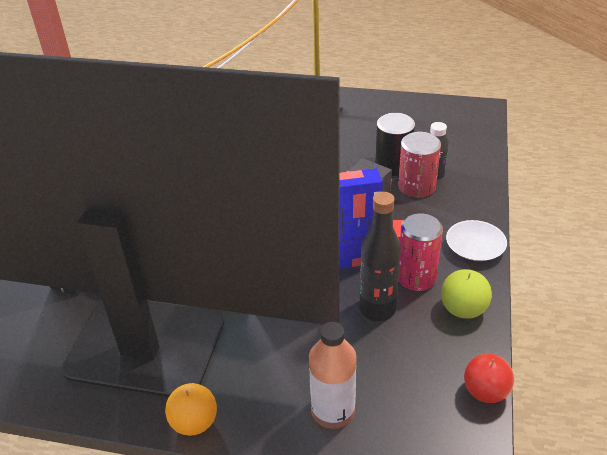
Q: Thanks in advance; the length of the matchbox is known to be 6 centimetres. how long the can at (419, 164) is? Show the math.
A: Depth ≈ 132.2 cm
Edges: (417, 197), (422, 132)
Span in the image = √((422 − 417)² + (197 − 132)²) = 65 px
Focal length ≈ 690 px
Physical span = depth × span in the image ÷ focal length = 132.2 × 65 ÷ 690 = 12.5 cm
